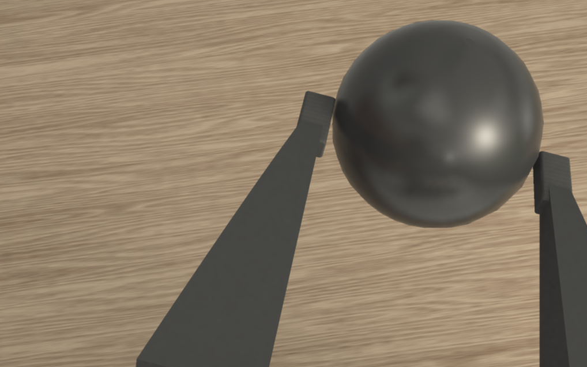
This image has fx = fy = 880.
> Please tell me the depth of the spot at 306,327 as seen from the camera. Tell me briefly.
Roughly 1745 mm from the viewpoint.
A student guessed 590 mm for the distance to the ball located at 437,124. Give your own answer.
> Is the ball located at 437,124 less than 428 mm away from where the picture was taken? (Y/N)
Y
